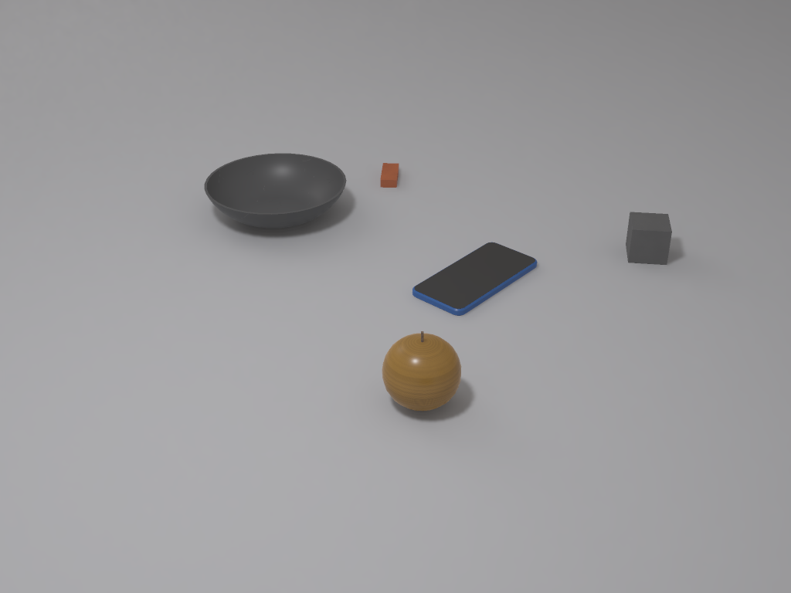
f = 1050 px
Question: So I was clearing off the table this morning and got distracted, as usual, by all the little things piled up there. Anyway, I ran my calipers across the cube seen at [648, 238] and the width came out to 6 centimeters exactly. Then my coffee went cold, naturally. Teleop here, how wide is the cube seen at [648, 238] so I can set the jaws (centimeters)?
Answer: 6

